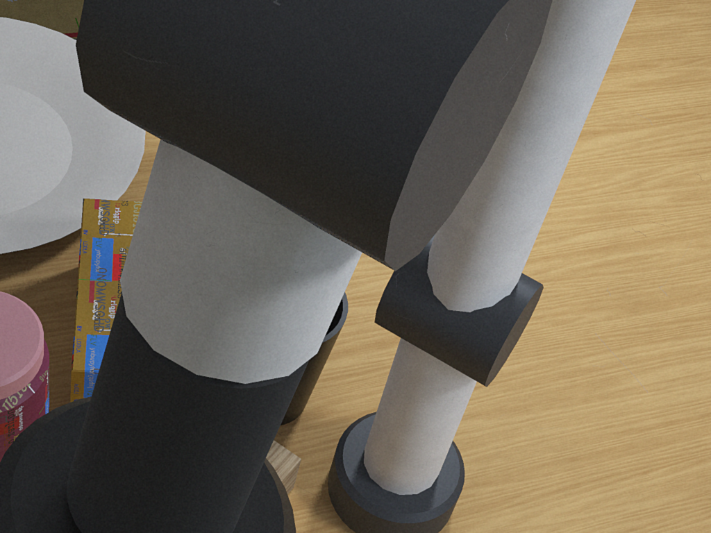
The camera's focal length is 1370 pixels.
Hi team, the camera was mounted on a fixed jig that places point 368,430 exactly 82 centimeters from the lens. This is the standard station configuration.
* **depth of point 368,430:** 82 centimeters
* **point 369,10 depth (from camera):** 22.1 centimeters
